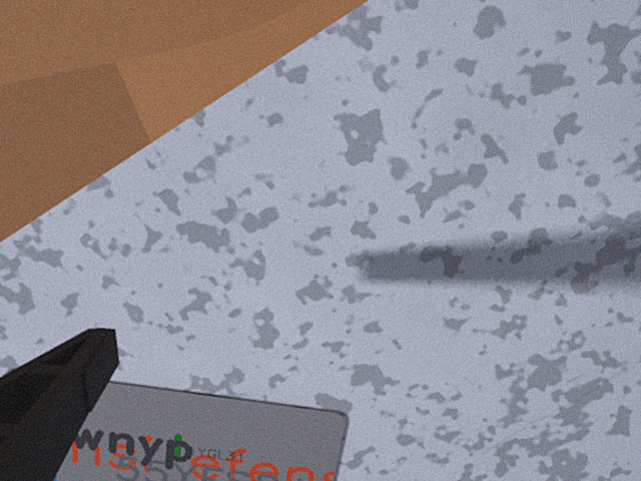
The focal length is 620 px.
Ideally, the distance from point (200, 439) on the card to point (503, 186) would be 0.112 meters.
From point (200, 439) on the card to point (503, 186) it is 0.098 meters.
